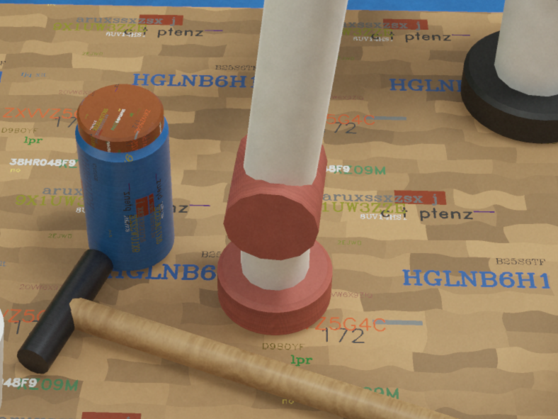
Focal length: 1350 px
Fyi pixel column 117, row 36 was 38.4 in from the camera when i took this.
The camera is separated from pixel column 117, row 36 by 38.4 in.
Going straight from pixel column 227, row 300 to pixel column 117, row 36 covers 11 in.
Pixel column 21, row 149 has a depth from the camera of 35 in.
